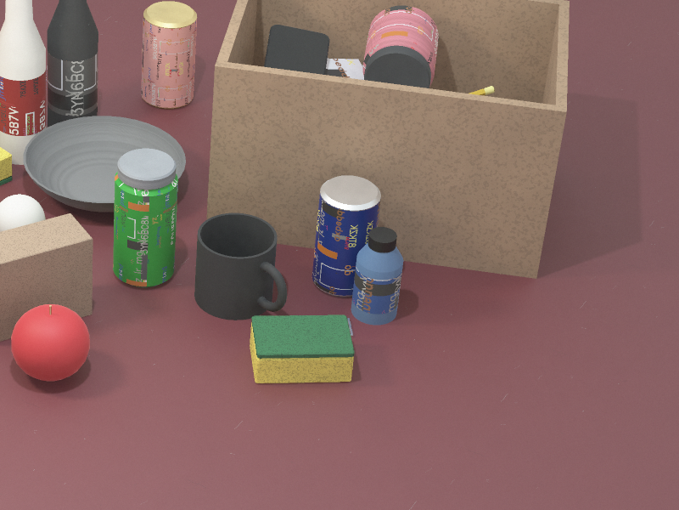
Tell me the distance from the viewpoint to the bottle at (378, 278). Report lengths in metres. 1.99 metres.
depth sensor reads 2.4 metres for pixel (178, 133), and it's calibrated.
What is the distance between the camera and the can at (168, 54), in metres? 2.39 metres.
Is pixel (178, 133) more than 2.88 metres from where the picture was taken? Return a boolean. False
